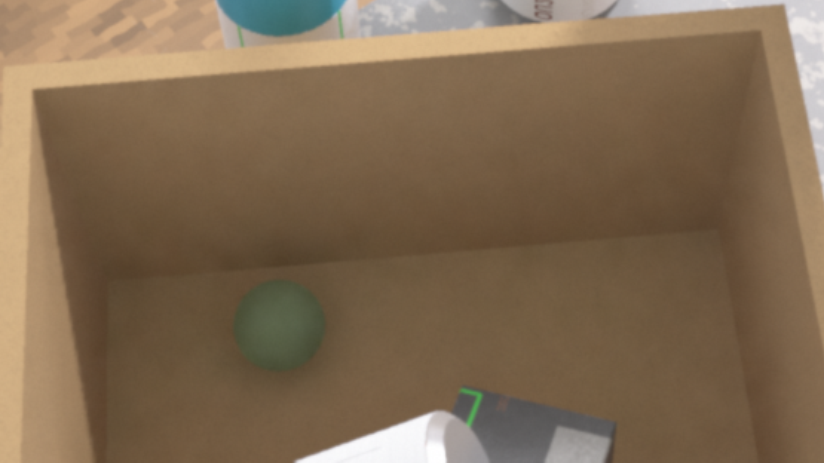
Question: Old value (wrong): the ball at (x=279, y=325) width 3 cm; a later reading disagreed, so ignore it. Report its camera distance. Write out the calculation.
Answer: Actual size: about 3.9 cm
Endpoints: (233, 325), (324, 325)
Apparent size = 324 - 233 = 91 px
Focal length: about 1950 px
Depth = focal length * actual size / apparent size = 1950 * 3.9 / 91 = 83.6 cm
